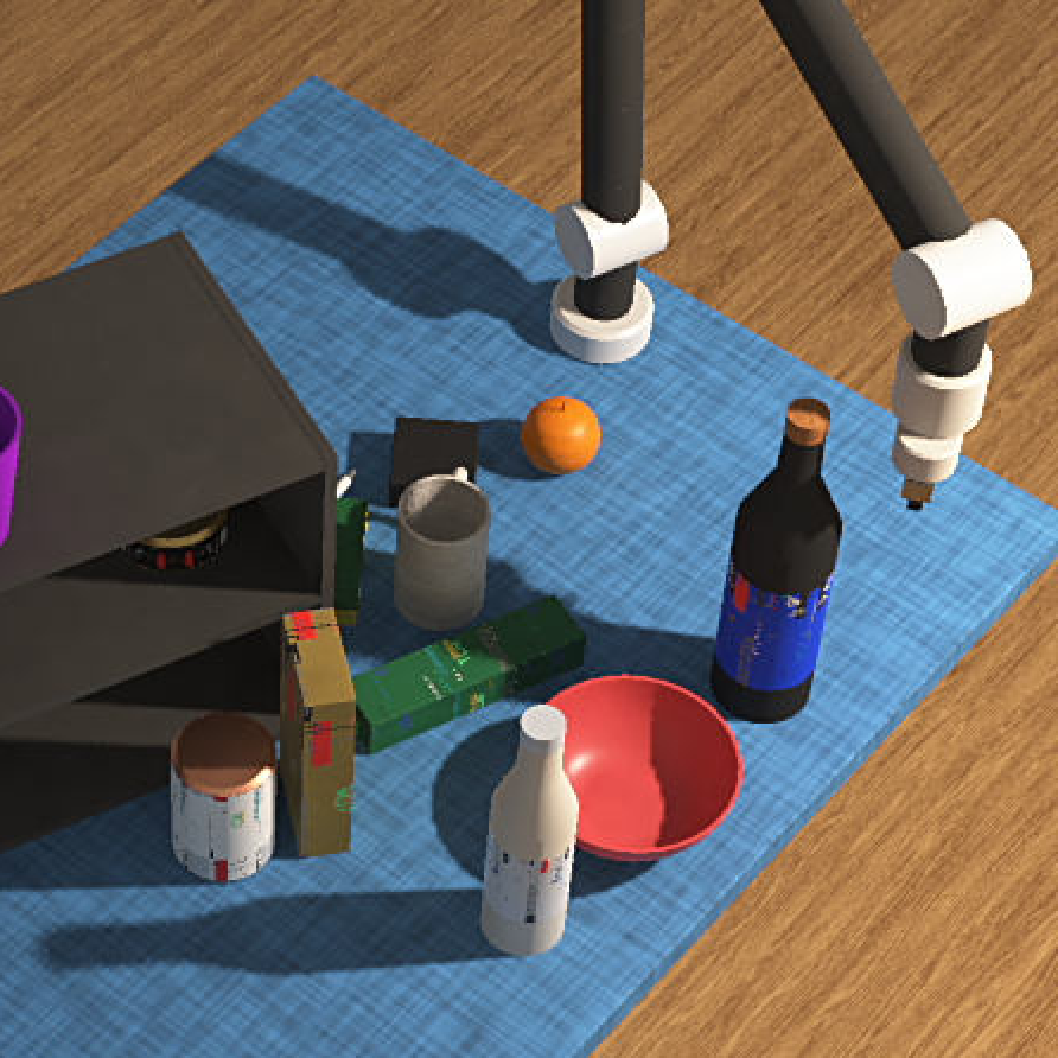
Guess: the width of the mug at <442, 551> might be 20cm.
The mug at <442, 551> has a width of 7cm.
